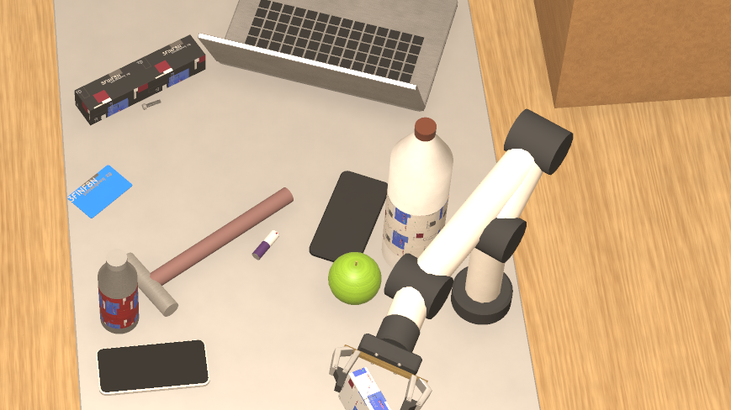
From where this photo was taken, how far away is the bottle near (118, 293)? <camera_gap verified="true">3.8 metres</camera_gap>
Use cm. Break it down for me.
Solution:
Depth ≈ 380.0 cm (your figure)
No estimate is needed, so the answer is 380.0 cm.
